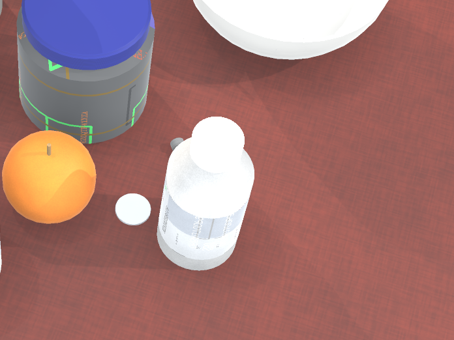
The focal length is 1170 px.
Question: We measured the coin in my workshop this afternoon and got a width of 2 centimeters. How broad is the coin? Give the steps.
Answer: Physical size = 2.0 cm (your figure)
So the width is 2.0 cm.
